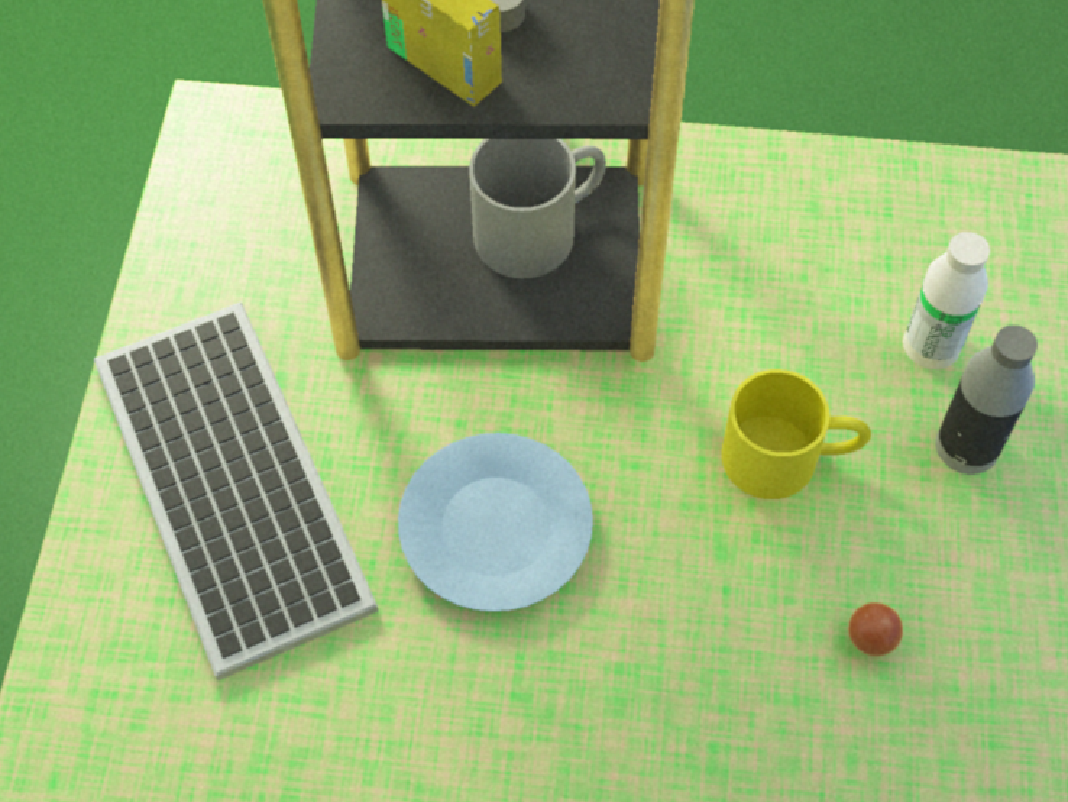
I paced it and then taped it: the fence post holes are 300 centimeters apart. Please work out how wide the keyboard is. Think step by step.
Depth ≈ 131.3 cm
Endpoints: (156, 519), (310, 457)
Span in the image = √((310 - 156)² + (519 - 457)²) = 166 px
Focal length ≈ 1670 px
Physical span = depth · span in the image / focal length = 131.3 · 166 / 1670 = 13.1 cm
